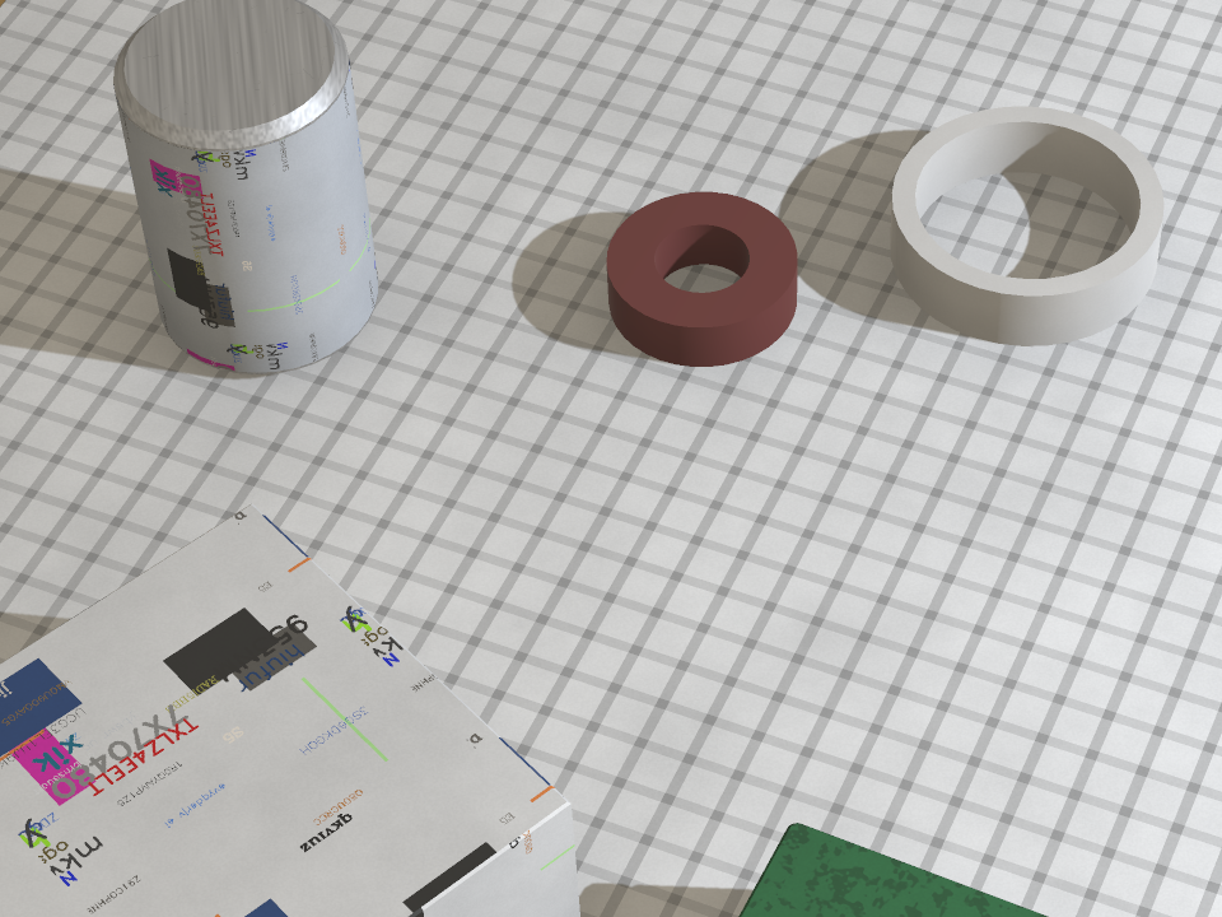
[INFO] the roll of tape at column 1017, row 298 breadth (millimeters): 90
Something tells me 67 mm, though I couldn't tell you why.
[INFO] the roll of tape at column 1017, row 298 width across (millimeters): 90
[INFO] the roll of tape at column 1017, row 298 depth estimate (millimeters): 1079
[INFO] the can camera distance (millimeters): 1020
